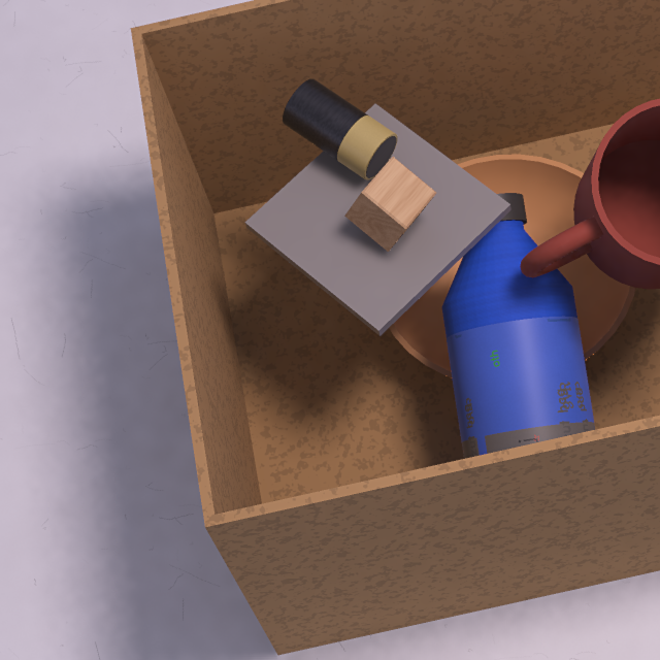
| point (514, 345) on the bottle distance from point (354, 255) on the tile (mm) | 86 |
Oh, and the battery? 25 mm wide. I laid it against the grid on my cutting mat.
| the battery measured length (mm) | 54 |
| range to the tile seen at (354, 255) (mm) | 905 |
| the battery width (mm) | 25 |
